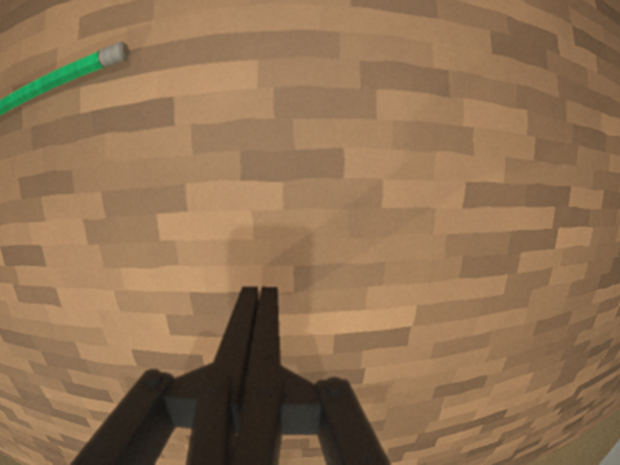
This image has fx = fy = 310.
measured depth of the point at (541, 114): 10.9cm
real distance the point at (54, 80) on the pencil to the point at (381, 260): 15cm
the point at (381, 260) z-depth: 12.1cm
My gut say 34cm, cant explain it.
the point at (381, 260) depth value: 12.1cm
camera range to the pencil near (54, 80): 8.2cm
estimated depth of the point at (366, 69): 10cm
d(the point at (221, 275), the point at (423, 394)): 12.4cm
